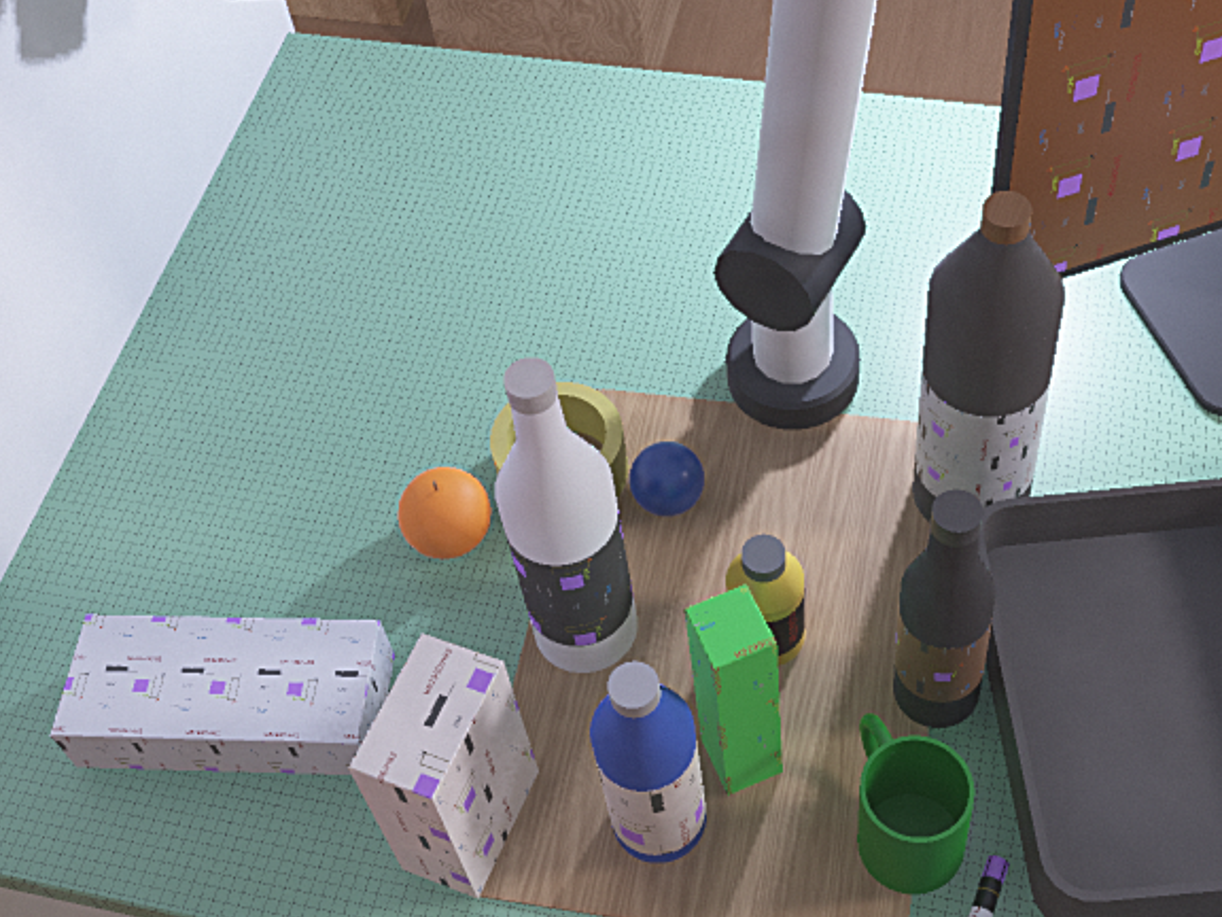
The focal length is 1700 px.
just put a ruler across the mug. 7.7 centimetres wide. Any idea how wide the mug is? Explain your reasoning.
Physical span ≈ 7.7 cm (from the question)
There's nothing to calculate: the width is 7.7 cm.
